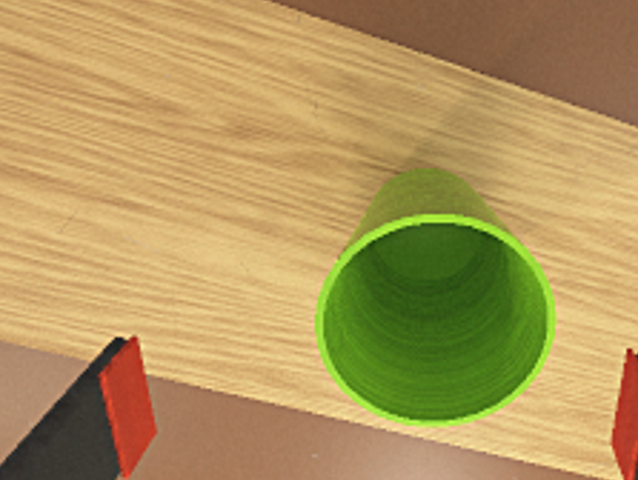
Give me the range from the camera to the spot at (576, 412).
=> Seen from the camera, the spot at (576, 412) lies at a depth of 38.3 cm.
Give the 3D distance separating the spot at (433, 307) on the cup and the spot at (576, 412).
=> The direct distance between the spot at (433, 307) on the cup and the spot at (576, 412) works out to 12.9 cm.
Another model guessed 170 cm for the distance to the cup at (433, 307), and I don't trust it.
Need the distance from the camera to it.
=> The z-distance from the camera to the cup at (433, 307) is 33.7 cm.
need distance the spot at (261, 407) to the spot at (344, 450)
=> The Euclidean distance from the spot at (261, 407) to the spot at (344, 450) measures 5.7 cm.
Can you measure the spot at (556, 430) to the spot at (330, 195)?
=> Going straight from the spot at (556, 430) to the spot at (330, 195) covers 19.8 cm.
